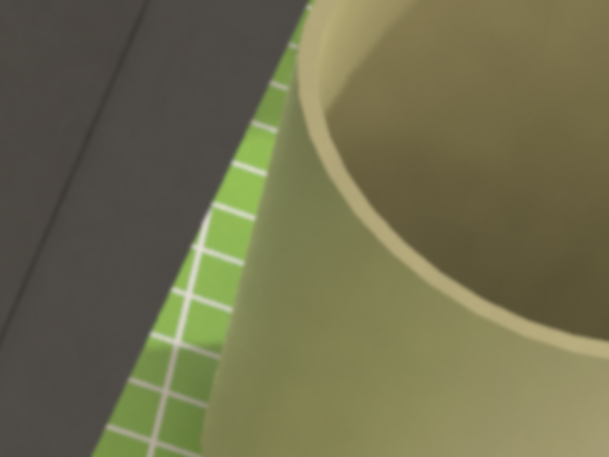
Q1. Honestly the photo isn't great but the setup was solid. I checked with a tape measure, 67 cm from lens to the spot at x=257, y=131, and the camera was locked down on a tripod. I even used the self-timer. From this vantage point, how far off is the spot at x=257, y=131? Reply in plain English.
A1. Using the given value, 67 cm.

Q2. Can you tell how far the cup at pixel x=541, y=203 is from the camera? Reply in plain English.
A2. Depth: 62.1 cm.

